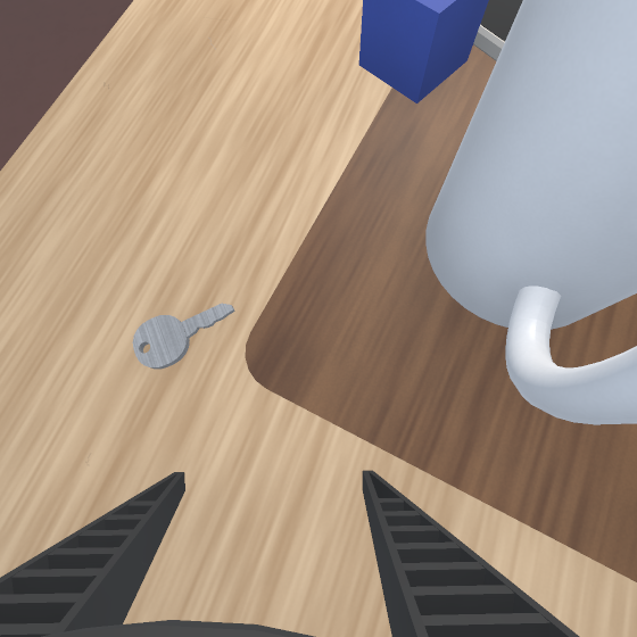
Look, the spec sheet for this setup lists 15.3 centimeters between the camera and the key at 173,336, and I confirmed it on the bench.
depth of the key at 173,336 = 15.3 centimeters.
